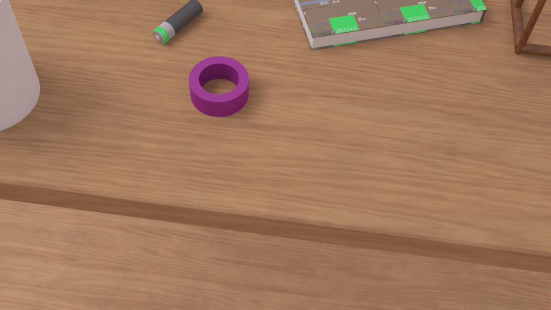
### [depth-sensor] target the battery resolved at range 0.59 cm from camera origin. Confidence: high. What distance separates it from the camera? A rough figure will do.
About 0.59 meters, going by the photo. Is 0.59 cm a typo?

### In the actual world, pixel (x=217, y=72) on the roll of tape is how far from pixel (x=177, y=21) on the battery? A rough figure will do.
0.06 meters

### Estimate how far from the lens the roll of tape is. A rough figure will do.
0.57 meters

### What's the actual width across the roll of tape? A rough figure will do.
0.05 meters

